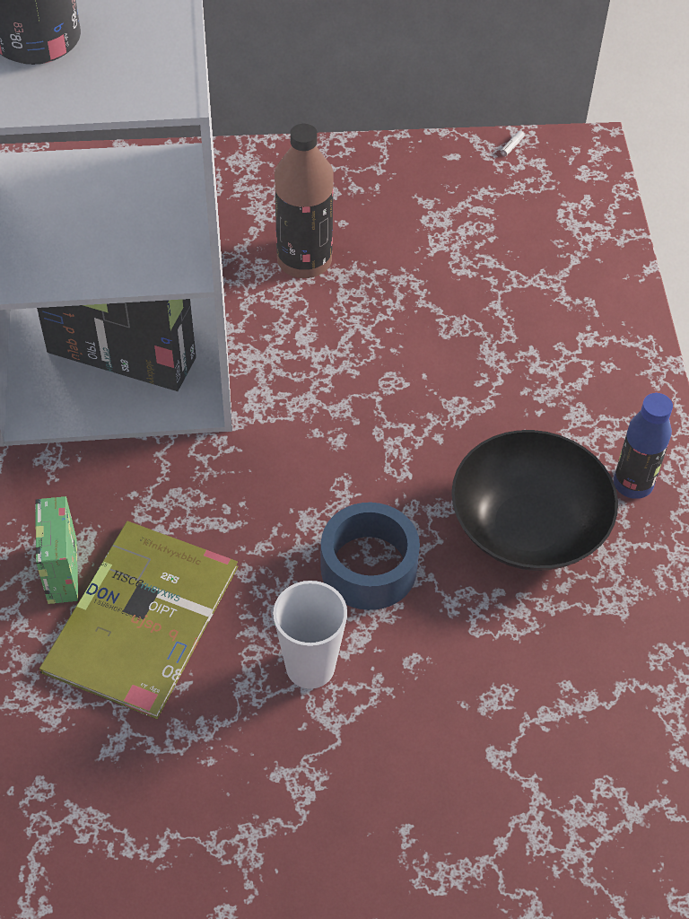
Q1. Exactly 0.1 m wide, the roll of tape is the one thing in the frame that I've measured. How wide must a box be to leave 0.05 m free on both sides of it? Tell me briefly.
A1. Going by the figure you gave, it's 0.2 m.

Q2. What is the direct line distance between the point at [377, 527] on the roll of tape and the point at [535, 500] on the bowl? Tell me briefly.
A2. Straight line: 0.18 m.

